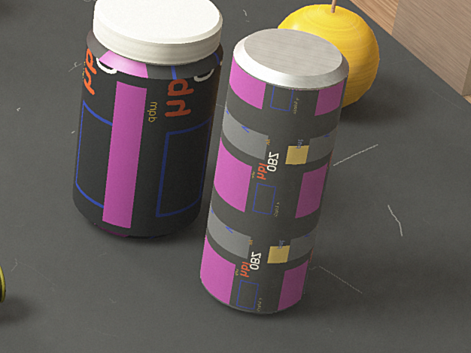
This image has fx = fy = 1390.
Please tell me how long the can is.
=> 0.139 m
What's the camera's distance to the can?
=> 0.631 m
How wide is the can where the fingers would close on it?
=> 0.052 m
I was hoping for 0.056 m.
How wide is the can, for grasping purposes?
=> 0.052 m
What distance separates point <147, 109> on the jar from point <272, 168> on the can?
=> 0.077 m
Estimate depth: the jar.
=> 0.676 m
